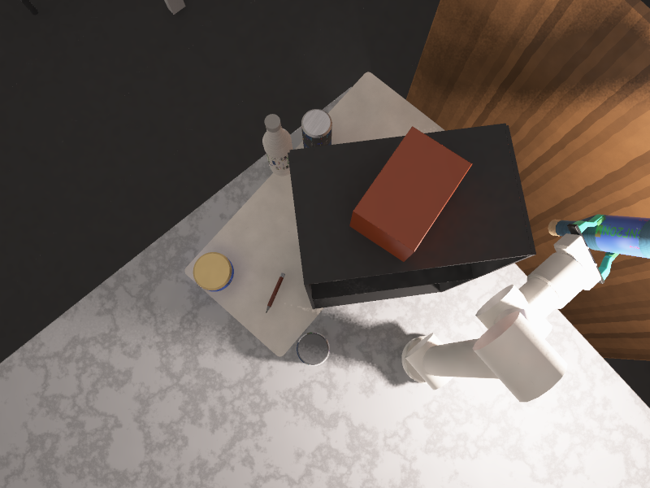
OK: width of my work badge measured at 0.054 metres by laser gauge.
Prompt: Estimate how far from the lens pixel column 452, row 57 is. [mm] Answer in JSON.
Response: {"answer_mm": 1305}

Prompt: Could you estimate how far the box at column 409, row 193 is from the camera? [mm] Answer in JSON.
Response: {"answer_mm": 557}

